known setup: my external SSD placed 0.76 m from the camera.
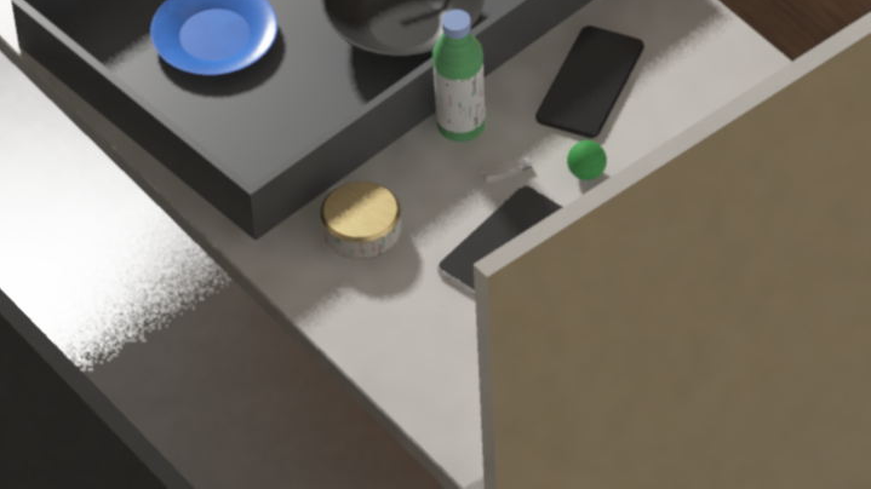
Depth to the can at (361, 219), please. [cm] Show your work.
True span ≈ 8.3 cm
Opposite edges: (321, 220), (400, 220)
Span in pixels = 400 - 321 = 79 px
Focal length ≈ 4110 px
Distance from the camera = focal length * true span / span in pixels = 4110 * 8.3 / 79 = 431.8 cm
